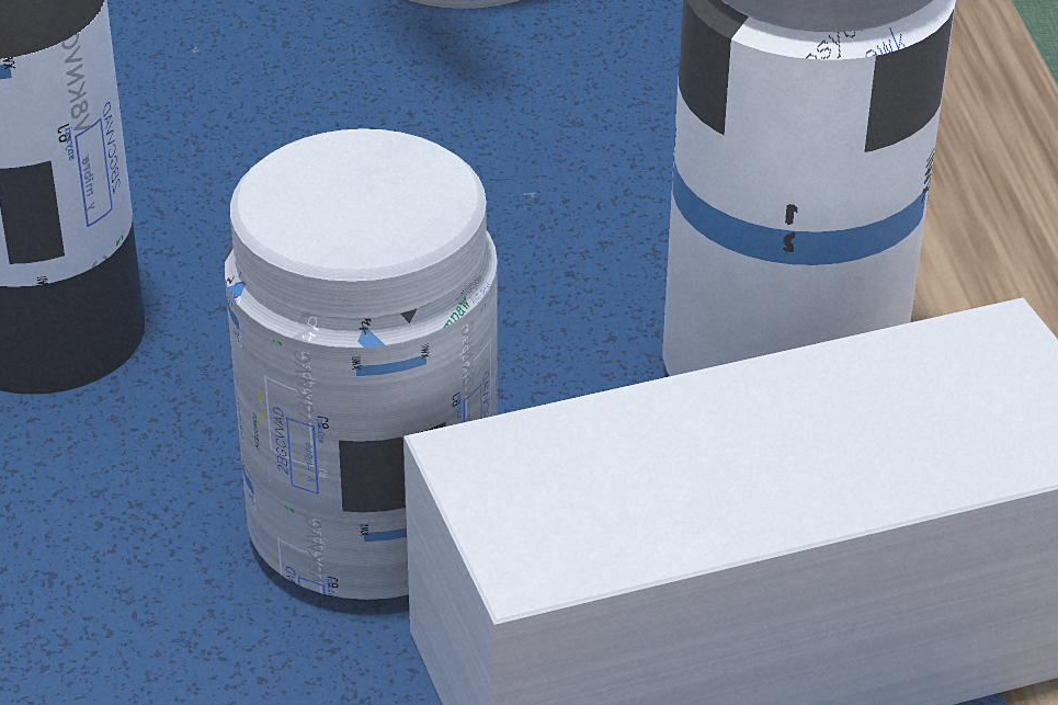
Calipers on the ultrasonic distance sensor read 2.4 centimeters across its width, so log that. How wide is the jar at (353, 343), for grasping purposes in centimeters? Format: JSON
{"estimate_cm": 6.7}

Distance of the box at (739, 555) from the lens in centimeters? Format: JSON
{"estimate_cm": 56.8}

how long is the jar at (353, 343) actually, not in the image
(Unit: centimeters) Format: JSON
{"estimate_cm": 12.2}

